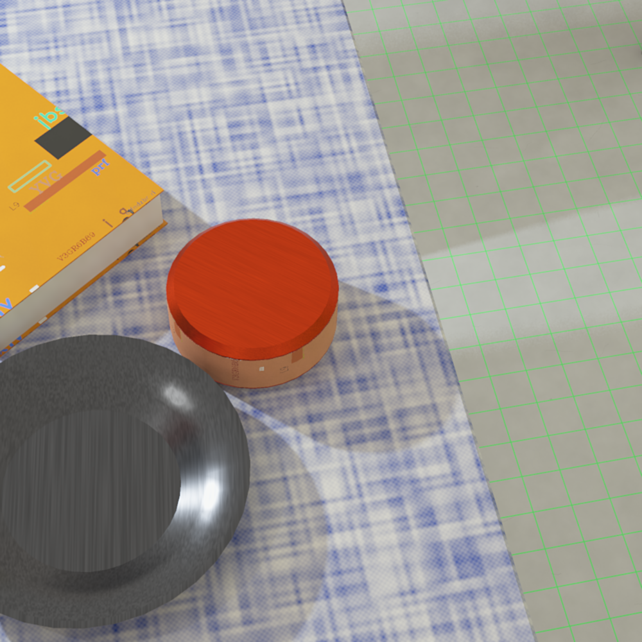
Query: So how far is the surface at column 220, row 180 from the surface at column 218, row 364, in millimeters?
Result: 134mm
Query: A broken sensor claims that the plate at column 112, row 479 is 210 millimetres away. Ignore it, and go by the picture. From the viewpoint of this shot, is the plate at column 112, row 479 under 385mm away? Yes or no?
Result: No
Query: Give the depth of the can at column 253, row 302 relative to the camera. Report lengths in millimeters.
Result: 640mm
